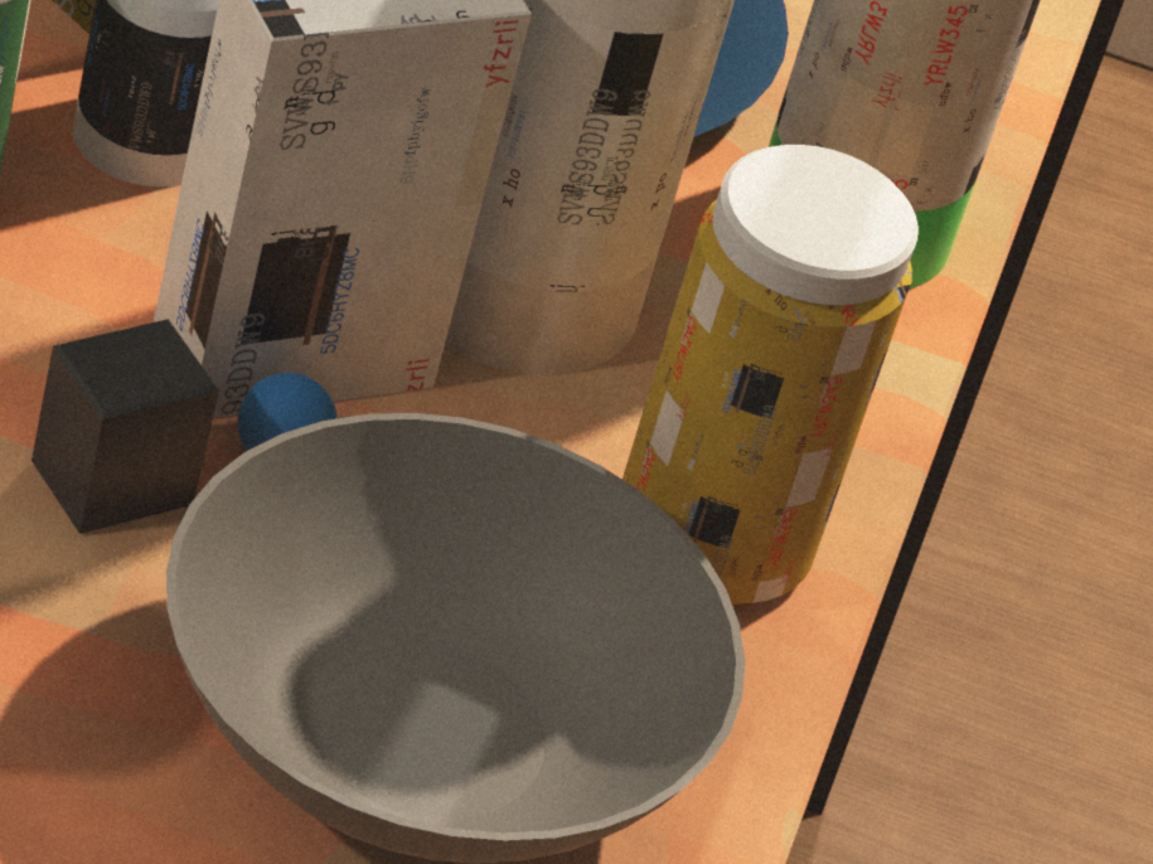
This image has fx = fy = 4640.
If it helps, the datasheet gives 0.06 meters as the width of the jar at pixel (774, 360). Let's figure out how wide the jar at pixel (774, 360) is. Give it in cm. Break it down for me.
Real span ≈ 6.0 cm (your figure)
So the width is 6.0 cm.
